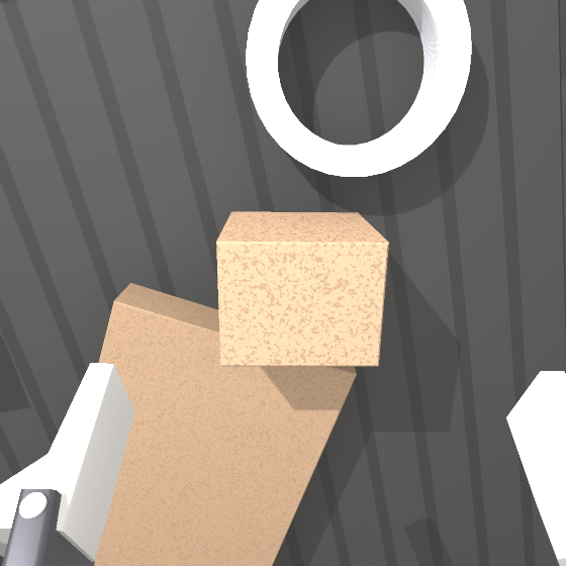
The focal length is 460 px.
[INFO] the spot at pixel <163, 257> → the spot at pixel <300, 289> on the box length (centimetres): 11
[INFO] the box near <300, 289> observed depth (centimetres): 20
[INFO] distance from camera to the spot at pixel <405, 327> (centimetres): 29
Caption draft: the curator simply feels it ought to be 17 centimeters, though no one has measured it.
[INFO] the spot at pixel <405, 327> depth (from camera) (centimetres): 29
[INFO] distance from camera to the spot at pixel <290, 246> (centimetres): 19
